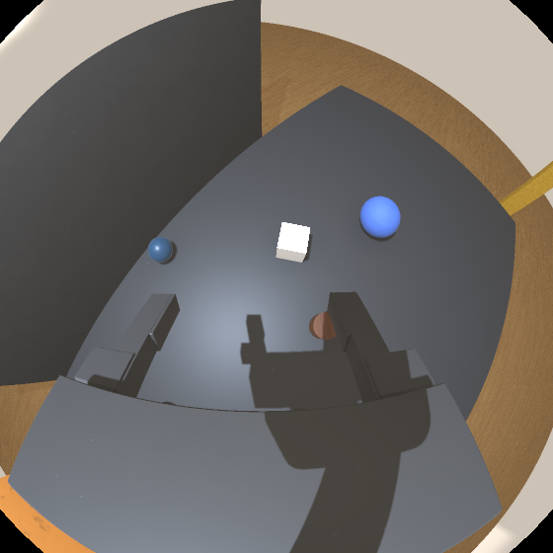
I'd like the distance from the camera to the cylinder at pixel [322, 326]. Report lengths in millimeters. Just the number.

281

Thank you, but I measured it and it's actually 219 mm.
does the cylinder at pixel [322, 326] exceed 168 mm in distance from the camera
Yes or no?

yes

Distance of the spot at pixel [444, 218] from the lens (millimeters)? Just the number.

290

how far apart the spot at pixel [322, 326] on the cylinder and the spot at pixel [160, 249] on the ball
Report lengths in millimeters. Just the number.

195

